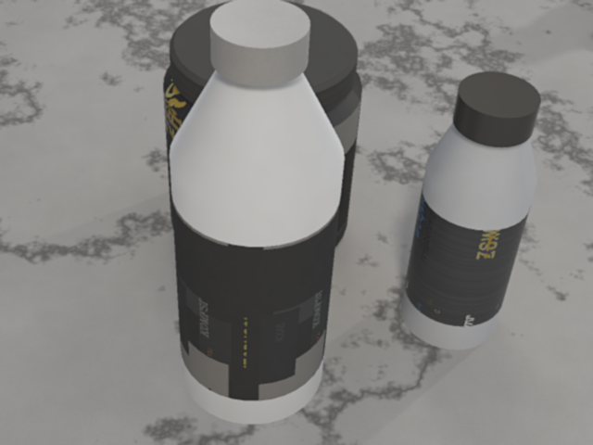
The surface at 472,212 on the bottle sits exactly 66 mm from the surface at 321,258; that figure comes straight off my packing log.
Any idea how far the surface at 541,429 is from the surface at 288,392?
Approx. 104 mm
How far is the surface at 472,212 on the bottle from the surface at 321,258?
66 mm
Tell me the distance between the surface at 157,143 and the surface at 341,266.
Approx. 133 mm
